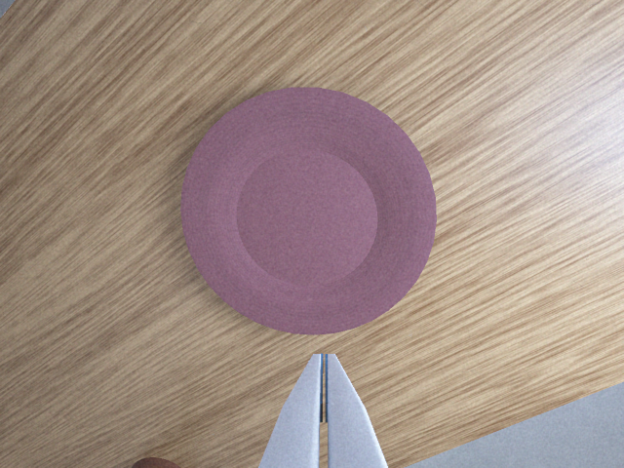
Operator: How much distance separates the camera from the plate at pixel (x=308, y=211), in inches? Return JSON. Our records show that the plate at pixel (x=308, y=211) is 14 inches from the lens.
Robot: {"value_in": 14}
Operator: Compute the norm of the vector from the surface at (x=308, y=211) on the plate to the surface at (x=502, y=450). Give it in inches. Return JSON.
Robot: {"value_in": 66}
